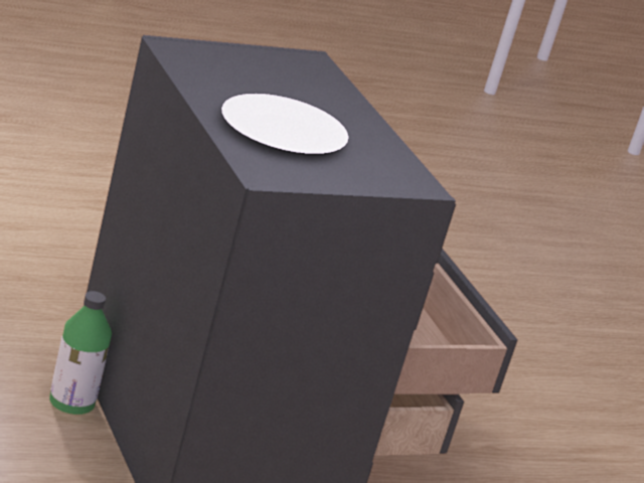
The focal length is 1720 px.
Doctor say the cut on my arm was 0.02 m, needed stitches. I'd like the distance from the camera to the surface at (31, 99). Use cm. 346
